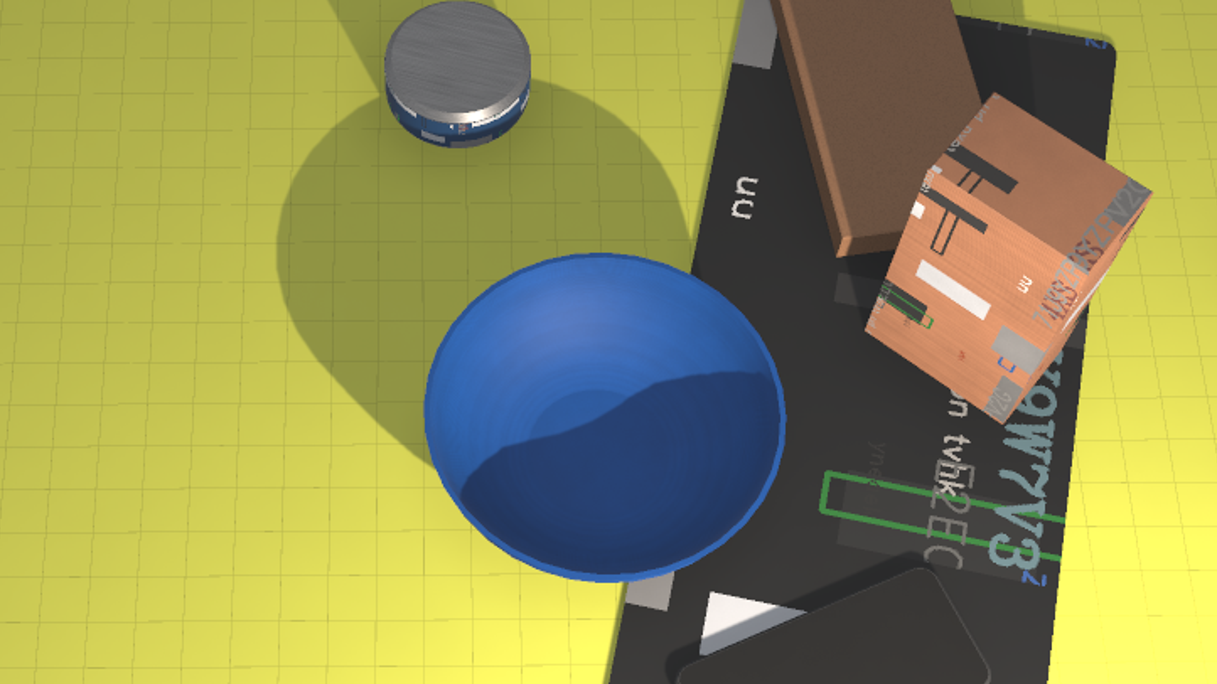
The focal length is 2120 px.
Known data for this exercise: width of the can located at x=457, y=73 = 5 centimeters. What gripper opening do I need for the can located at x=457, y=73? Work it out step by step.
True size ≈ 5.0 cm, as given
There's nothing to calculate: the width is 5.0 cm.
